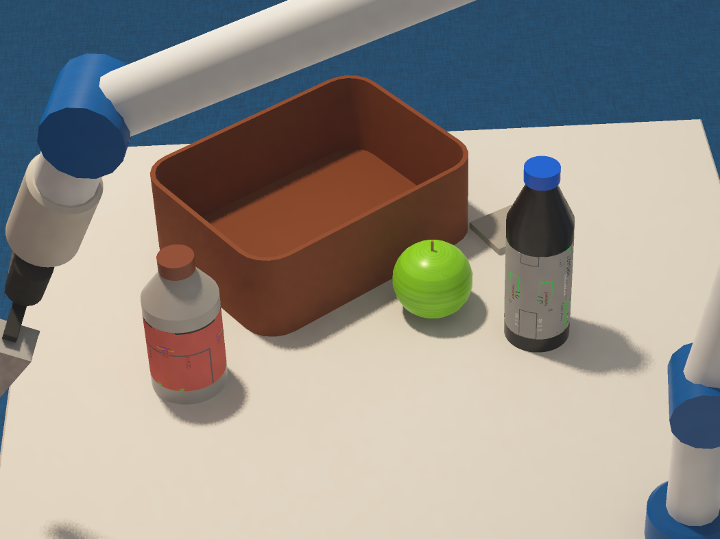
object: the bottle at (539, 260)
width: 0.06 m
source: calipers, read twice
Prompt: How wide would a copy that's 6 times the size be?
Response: 0.36 m

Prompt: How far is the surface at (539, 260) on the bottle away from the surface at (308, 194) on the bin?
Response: 0.34 m

